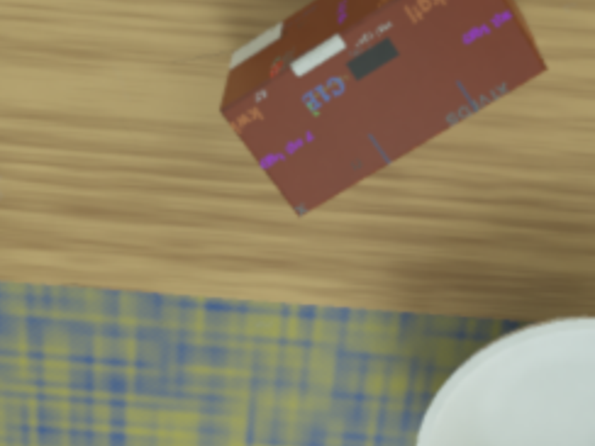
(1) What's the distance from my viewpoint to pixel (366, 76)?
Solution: 257 mm
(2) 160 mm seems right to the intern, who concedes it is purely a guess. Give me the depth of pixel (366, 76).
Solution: 257 mm
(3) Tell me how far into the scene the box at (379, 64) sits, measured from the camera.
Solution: 255 mm
